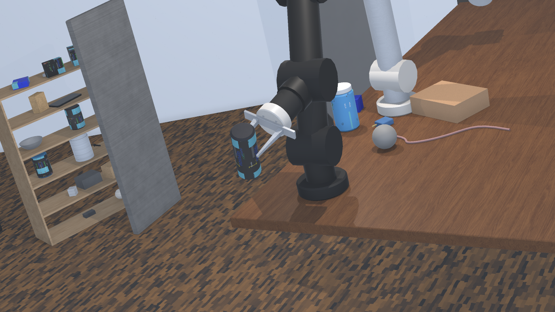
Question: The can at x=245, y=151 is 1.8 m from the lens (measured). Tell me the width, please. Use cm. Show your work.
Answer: Distance from the camera ≈ 180.0 cm, as given
Opposite edges: (234, 153), (257, 148)
Size in the image = √((257 − 234)² + (153 − 148)²) = 24 px
Focal length ≈ 850 px
Physical size = distance from the camera × size in the image ÷ focal length = 180.0 × 24 ÷ 850 = 5.1 cm
